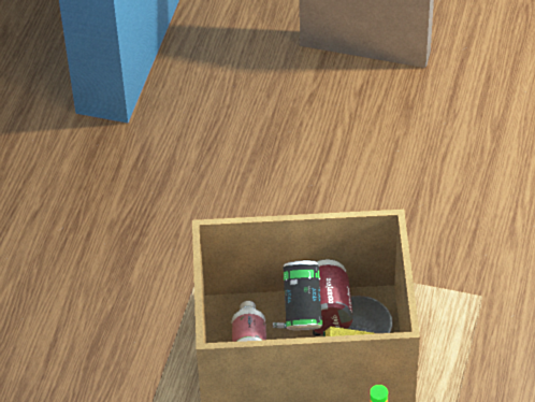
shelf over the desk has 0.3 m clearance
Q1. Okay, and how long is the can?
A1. 0.12 m

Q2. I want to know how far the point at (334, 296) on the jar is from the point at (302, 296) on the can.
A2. 0.09 m

